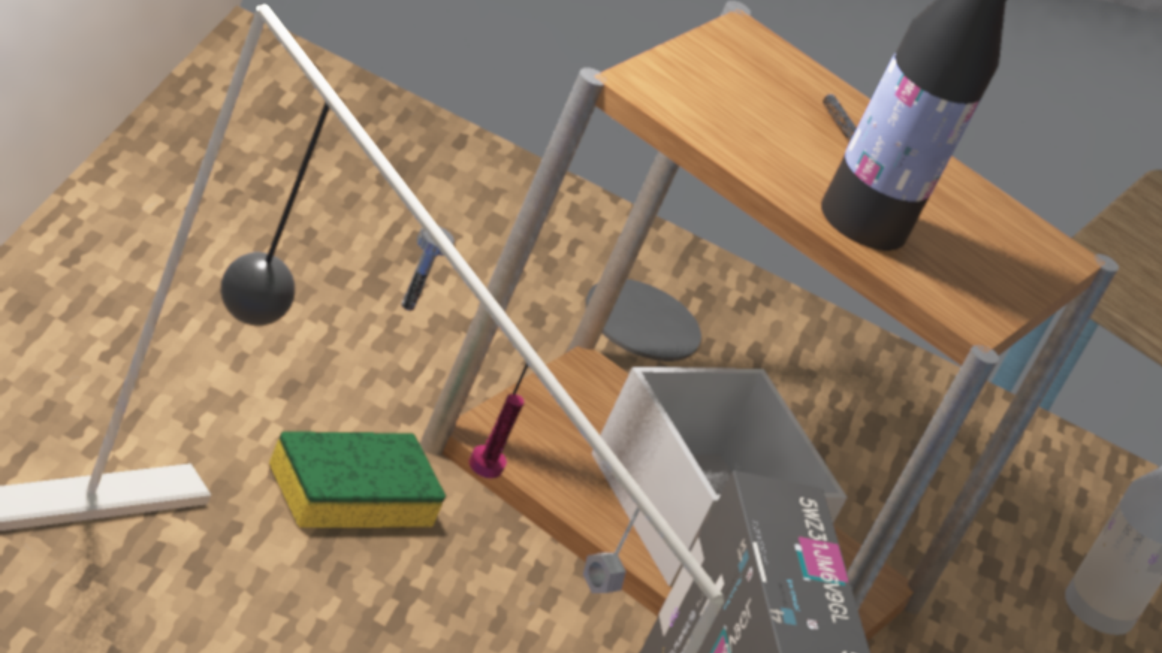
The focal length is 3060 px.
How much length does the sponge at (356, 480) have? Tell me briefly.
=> 0.4 ft.
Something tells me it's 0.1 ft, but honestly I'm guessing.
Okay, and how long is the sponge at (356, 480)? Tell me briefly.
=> It comes to about 0.4 ft.
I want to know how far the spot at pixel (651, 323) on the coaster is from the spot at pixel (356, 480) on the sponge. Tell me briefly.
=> My estimate is 1.3 ft.
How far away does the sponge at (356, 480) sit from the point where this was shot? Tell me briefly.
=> It's roughly 6.6 ft from the lens.
